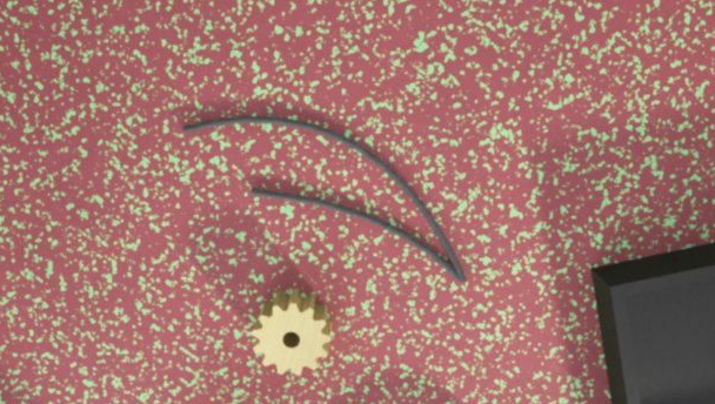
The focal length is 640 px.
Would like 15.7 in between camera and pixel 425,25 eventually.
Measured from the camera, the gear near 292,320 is 13.5 in away.
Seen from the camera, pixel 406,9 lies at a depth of 12.7 in.
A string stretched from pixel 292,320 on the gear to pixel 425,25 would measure 6.7 in.
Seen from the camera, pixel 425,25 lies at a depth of 12.8 in.
